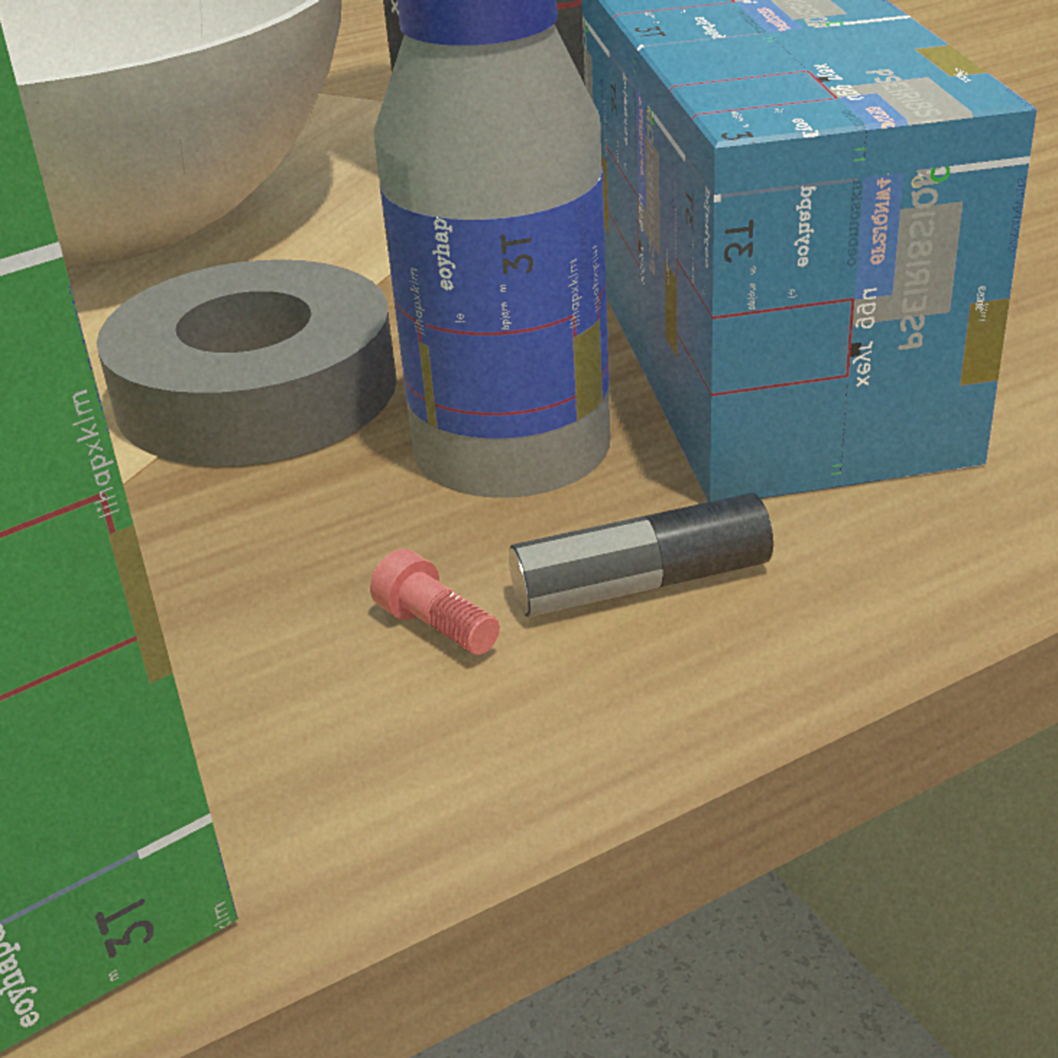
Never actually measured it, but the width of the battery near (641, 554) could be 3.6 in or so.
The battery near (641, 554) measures 0.5 in across.
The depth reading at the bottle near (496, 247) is 11.2 in.
